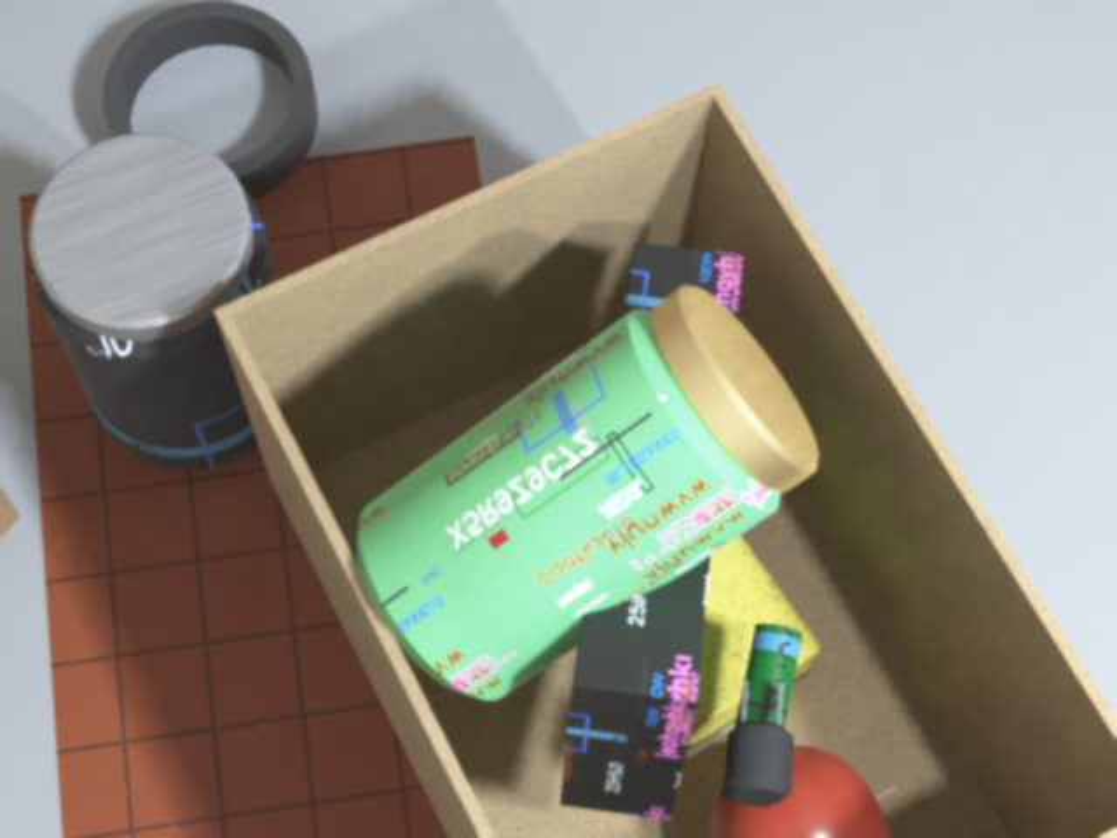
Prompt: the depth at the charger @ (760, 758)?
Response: 75.2cm

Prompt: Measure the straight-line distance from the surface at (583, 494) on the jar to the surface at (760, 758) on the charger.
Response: 13.7cm

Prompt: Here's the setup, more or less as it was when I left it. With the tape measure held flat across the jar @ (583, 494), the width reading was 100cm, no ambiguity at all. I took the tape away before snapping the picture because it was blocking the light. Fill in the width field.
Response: Roughly 7.6cm. The 100cm figure must have the wrong number or unit.

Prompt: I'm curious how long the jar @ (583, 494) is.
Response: 15.4cm

